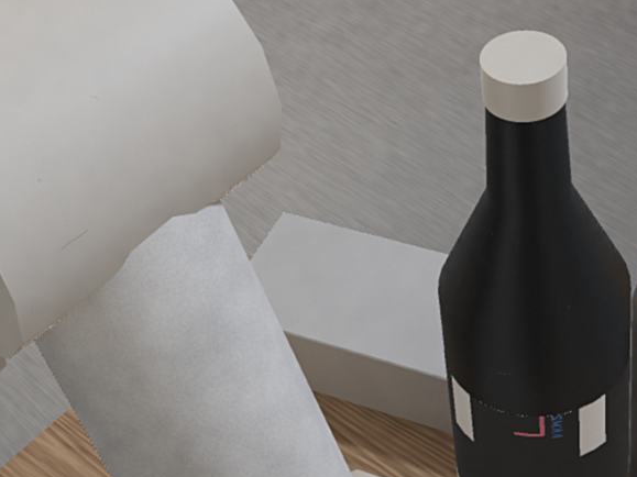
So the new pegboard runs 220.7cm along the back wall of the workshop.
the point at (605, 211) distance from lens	90.4cm
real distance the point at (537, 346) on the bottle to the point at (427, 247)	31.4cm
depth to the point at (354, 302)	81.6cm
